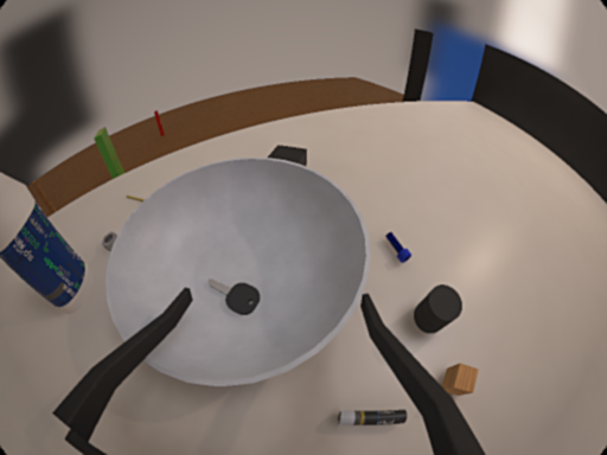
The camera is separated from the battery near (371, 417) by 105 millimeters.
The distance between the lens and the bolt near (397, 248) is 198 millimeters.
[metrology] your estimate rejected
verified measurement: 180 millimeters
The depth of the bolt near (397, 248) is 180 millimeters.
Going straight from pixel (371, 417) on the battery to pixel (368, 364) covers 36 millimeters.
